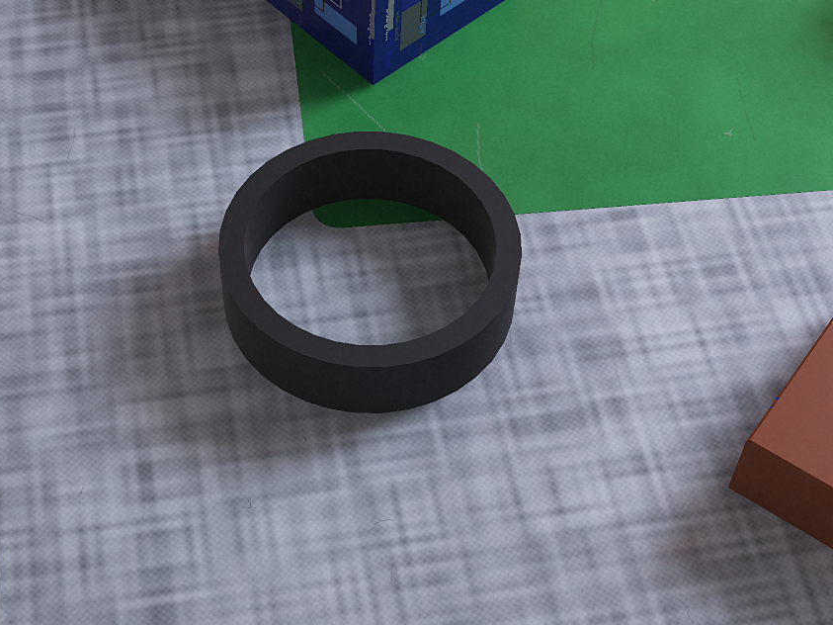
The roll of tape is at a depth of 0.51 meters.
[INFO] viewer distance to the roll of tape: 0.51 meters
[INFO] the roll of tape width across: 0.089 meters
